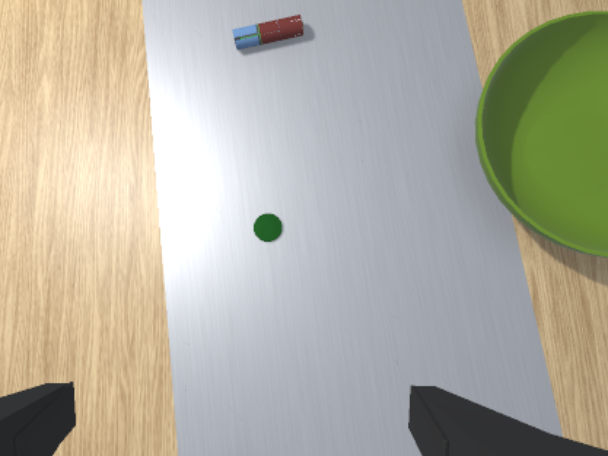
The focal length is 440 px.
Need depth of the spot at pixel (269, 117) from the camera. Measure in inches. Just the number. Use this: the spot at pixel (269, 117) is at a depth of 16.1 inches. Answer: 16.1
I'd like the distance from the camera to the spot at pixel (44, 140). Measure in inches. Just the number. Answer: 16.2
